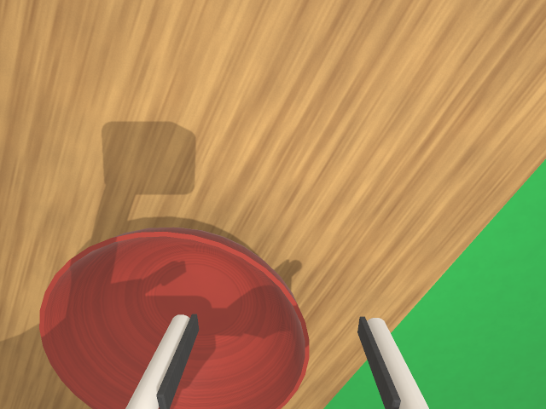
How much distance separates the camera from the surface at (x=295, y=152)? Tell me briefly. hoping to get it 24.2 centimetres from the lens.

It's about 18 centimetres away.

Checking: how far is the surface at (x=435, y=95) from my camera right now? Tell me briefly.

Around 16.7 centimetres.

